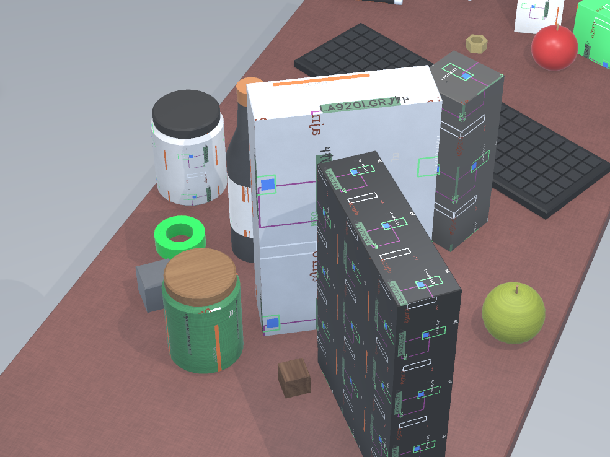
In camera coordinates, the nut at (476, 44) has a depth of 185.3 cm.
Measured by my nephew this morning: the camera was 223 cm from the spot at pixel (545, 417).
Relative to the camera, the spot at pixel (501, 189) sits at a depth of 163.7 cm.
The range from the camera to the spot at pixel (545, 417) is 223 cm.
